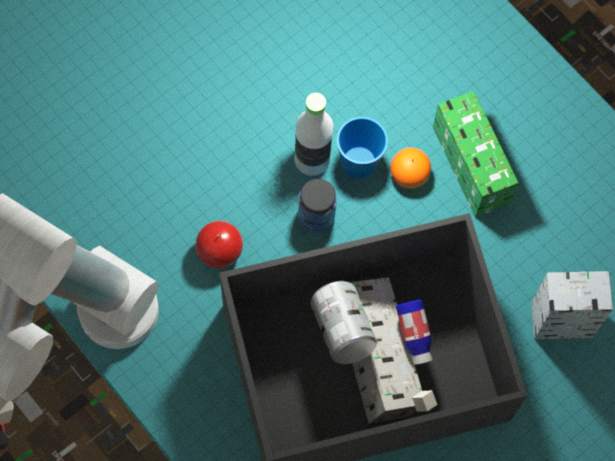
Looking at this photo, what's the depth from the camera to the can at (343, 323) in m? approximately 2.31 meters
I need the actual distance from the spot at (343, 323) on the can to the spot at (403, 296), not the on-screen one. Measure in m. approximately 0.21 meters
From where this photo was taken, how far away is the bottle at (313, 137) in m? approximately 2.42 meters
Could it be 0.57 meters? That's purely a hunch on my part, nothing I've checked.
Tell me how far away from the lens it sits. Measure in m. approximately 2.42 meters
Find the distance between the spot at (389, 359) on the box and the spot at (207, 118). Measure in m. approximately 0.54 meters
